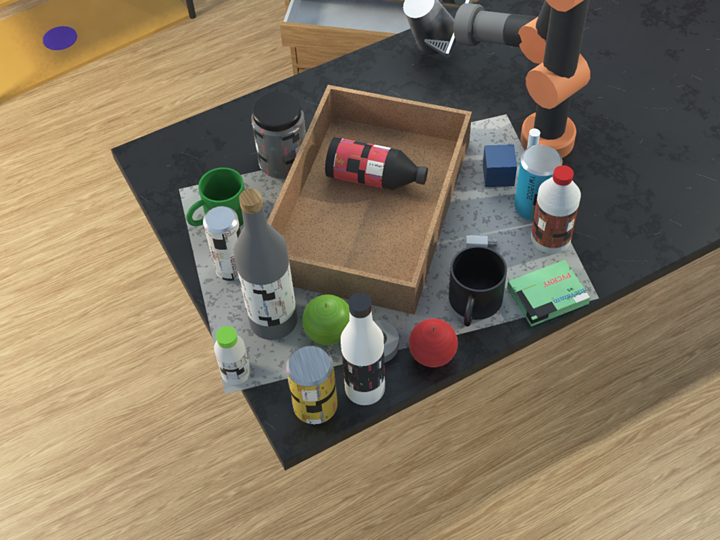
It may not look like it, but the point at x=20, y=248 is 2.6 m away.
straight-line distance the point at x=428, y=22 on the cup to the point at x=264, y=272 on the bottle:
0.7 m.
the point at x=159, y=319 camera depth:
2.5 m.
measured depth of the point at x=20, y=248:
2.6 m.
